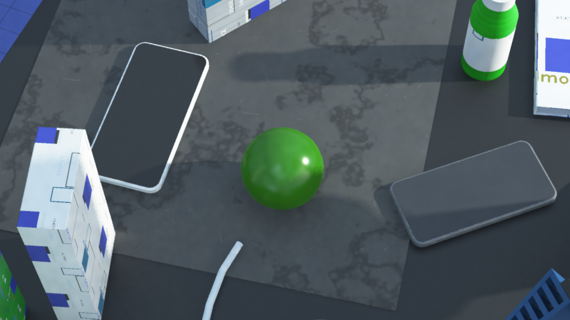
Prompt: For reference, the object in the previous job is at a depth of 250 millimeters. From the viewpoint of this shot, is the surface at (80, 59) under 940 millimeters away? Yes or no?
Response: No

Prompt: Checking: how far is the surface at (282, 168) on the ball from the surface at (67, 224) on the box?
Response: 216 millimeters

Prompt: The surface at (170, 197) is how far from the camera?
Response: 1065 millimeters

